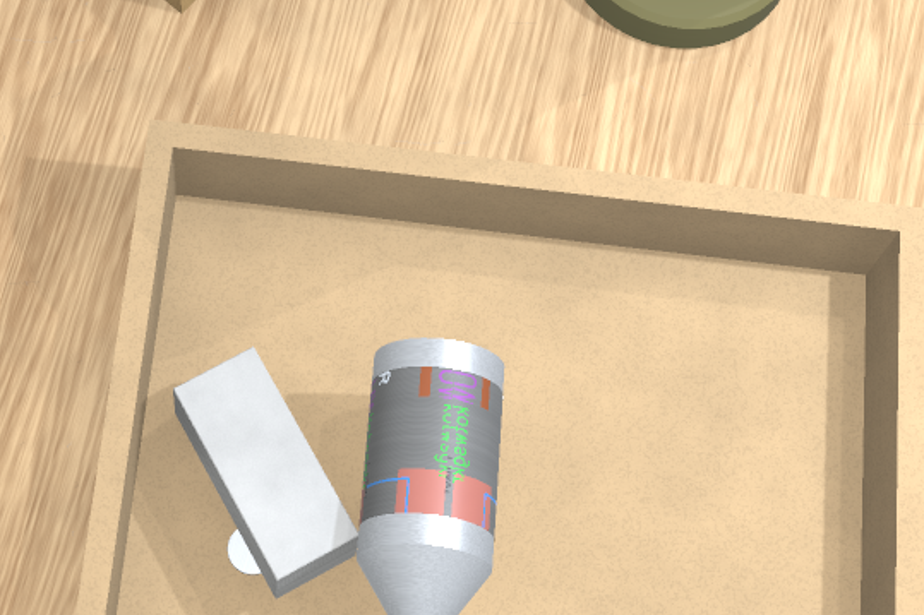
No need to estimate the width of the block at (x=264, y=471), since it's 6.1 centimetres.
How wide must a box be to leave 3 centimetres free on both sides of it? 12.1 centimetres
